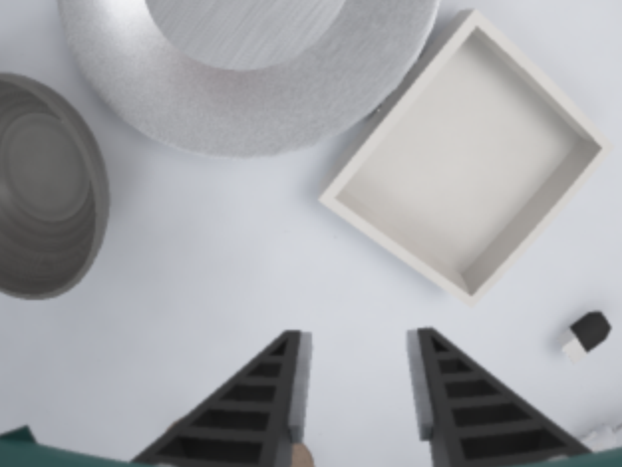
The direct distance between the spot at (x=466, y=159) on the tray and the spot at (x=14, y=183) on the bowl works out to 22.7 cm.
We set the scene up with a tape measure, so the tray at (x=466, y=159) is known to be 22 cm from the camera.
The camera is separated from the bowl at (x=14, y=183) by 23.4 cm.
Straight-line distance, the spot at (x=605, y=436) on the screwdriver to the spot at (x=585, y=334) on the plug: 10.4 cm.
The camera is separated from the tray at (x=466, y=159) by 22 cm.
